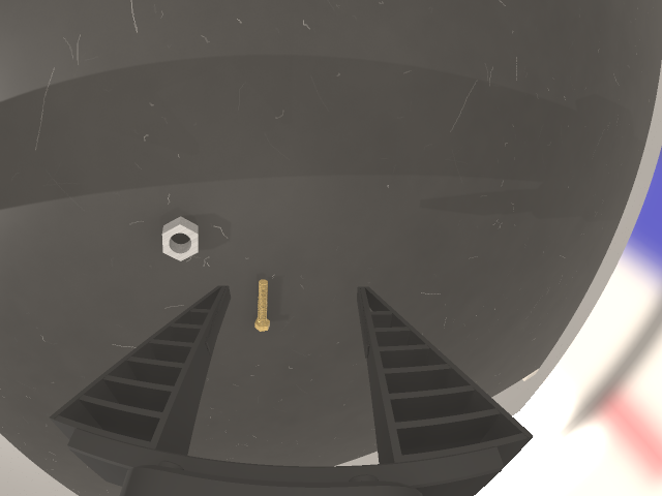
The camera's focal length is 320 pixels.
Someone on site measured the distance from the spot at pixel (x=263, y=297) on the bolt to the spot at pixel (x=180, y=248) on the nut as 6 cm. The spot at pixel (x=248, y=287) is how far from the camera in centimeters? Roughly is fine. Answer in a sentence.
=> In camera coordinates, the spot at pixel (x=248, y=287) has a depth of 20 cm.
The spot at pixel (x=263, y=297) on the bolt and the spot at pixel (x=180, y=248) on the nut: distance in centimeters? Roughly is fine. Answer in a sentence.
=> The spot at pixel (x=263, y=297) on the bolt and the spot at pixel (x=180, y=248) on the nut are 6 cm apart.
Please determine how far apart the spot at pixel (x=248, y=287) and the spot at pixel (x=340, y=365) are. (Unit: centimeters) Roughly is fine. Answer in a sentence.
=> The Euclidean distance from the spot at pixel (x=248, y=287) to the spot at pixel (x=340, y=365) measures 13 cm.
